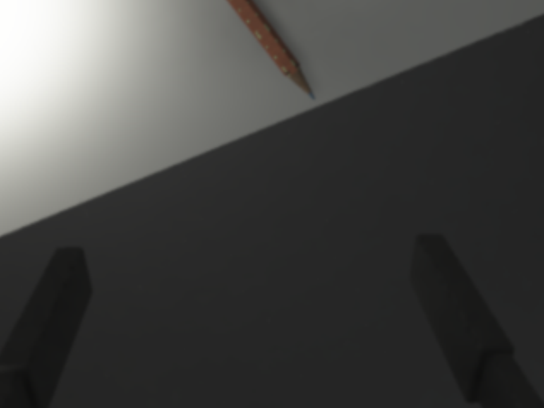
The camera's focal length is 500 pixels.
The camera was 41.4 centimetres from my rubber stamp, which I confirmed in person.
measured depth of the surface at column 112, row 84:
23.8 centimetres
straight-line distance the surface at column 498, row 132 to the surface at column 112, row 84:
109 centimetres
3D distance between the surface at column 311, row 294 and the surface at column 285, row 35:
119.3 centimetres
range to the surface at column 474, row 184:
121.9 centimetres
